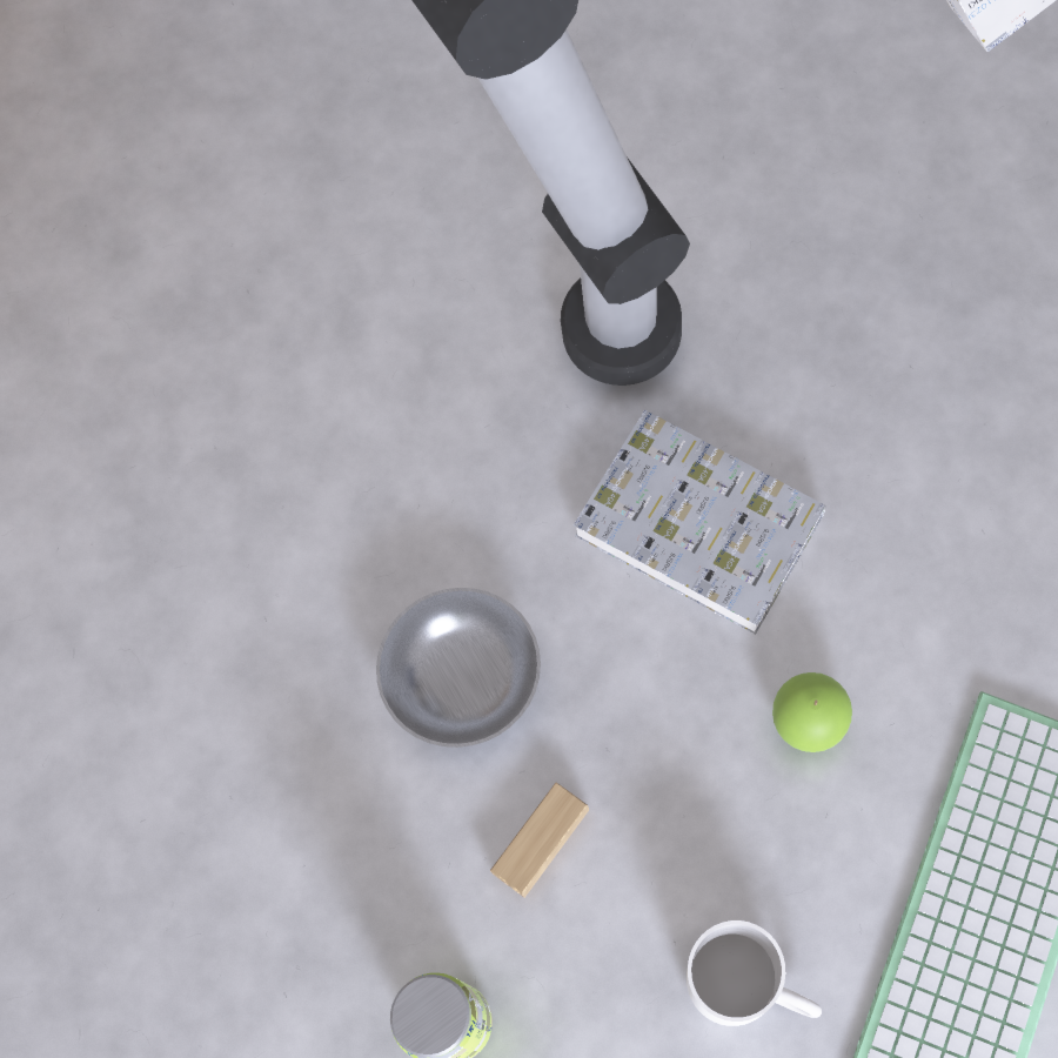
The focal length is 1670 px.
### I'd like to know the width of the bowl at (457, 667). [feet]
0.5

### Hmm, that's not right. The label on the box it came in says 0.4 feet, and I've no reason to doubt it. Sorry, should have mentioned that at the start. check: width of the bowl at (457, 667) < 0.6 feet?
yes

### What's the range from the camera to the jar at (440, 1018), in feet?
3.5

